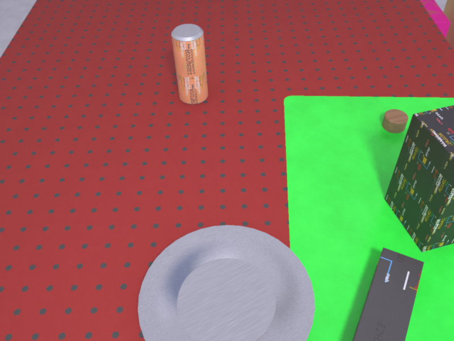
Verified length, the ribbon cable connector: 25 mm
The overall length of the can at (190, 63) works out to 139 mm.
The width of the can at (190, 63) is 50 mm.
